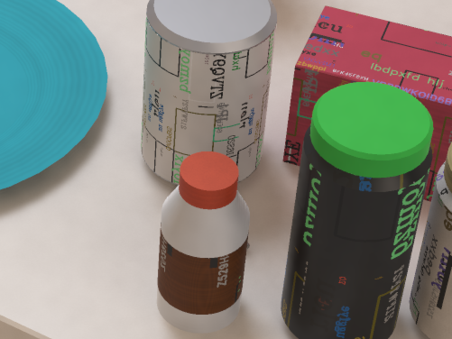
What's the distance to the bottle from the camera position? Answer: 777 millimeters
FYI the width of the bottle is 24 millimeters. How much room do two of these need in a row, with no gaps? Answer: 48 millimeters
